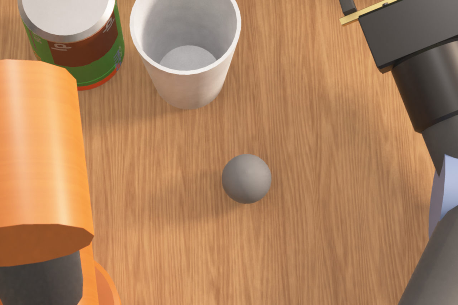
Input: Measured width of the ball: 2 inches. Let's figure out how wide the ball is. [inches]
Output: 2 inches
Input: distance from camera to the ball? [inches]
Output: 52 inches
